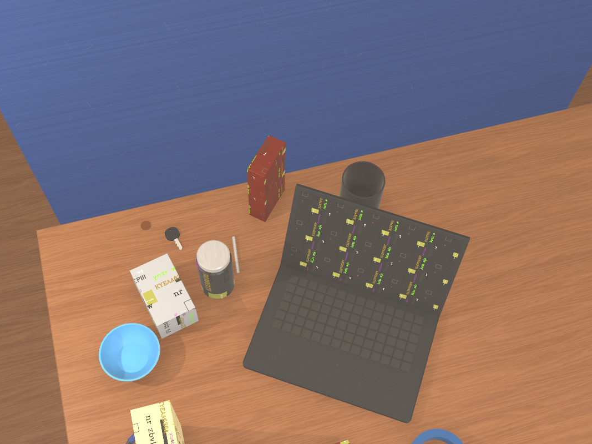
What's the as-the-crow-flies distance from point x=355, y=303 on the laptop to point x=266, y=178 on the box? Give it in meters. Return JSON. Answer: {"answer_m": 0.29}
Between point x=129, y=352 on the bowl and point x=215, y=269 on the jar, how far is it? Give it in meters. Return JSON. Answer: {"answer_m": 0.23}
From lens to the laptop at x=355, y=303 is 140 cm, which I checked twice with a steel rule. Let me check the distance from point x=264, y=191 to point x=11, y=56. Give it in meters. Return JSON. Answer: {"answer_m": 0.49}
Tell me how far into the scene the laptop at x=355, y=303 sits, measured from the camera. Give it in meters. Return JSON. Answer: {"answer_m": 1.4}
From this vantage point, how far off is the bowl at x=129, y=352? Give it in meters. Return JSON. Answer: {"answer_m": 1.36}
